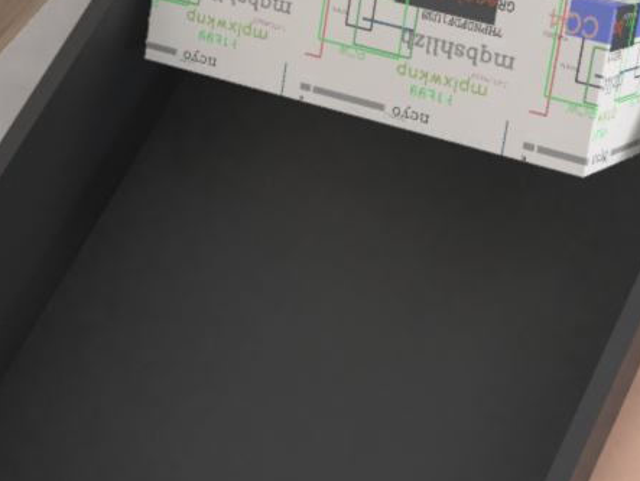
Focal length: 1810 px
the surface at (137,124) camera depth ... 83.8 cm.
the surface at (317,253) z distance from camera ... 82.8 cm.
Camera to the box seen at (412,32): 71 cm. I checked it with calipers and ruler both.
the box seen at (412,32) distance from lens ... 71 cm.
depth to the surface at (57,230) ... 79.6 cm.
